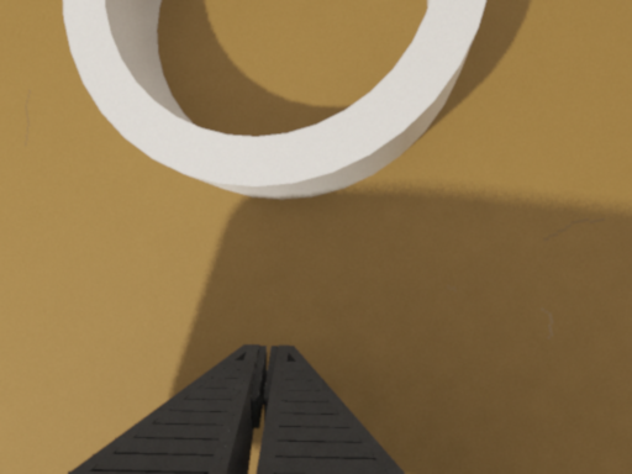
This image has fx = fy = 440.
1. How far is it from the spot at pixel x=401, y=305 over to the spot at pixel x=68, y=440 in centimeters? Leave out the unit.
10.3
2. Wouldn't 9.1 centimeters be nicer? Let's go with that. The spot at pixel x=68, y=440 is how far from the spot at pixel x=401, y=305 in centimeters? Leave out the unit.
10.3
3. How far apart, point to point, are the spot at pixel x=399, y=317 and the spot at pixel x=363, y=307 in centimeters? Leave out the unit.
0.9
